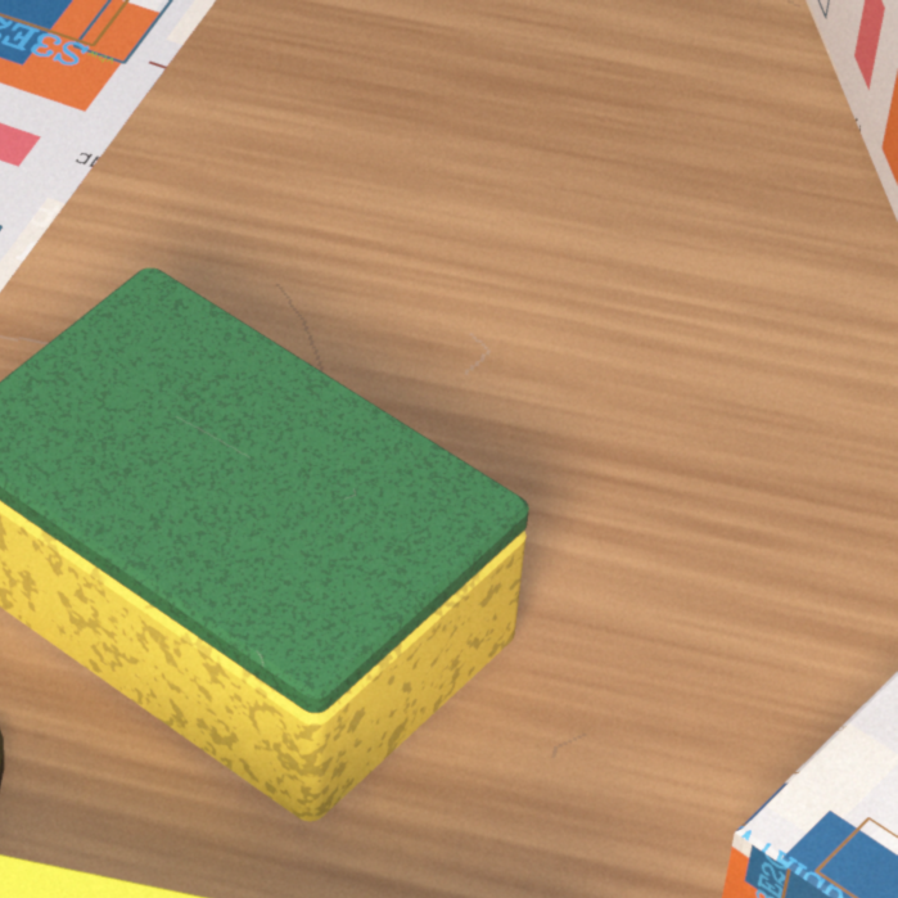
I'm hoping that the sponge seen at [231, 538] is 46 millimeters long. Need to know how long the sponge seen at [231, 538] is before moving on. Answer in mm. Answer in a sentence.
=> The longest visible dimension of the sponge seen at [231, 538] is 94 millimeters.
